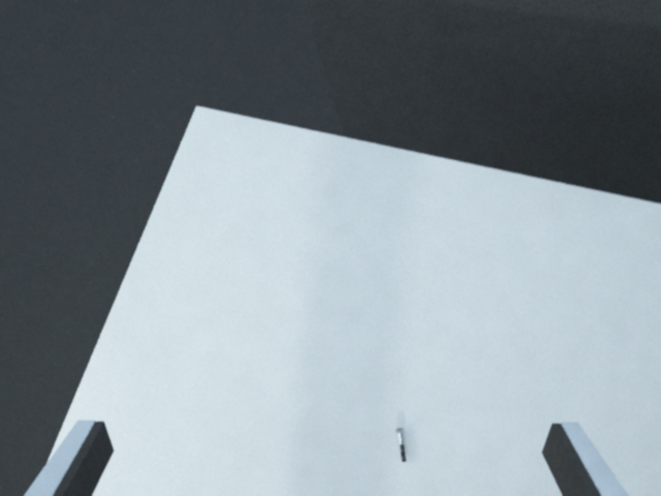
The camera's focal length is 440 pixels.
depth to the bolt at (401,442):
34 cm
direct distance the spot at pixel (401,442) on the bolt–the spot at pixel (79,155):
144.4 cm
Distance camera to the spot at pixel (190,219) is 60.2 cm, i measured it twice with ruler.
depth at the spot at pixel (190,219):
60.2 cm
